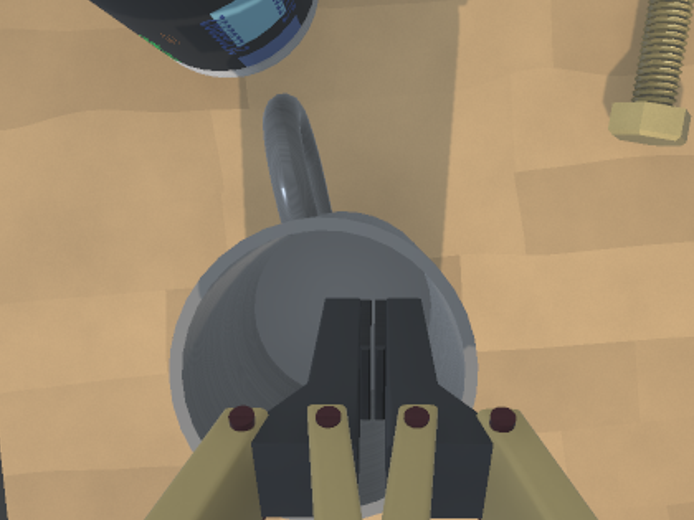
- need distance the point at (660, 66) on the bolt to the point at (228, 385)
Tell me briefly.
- That's roughly 0.181m.
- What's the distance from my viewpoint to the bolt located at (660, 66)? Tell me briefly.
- The depth is 0.258m.
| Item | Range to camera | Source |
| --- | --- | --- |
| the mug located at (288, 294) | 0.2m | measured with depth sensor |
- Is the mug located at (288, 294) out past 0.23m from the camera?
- No.
